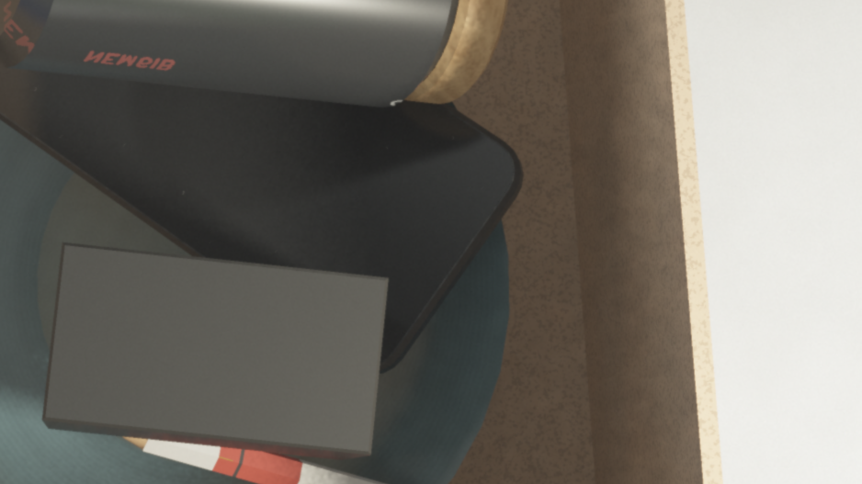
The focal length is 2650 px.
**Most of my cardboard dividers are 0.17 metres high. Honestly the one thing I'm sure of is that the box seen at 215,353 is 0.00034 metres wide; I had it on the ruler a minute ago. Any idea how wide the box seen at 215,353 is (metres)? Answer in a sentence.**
It looks closer to 0.046 metres, so I'd double-check that 0.00034 metres.

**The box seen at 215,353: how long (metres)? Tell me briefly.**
0.082 metres or so.

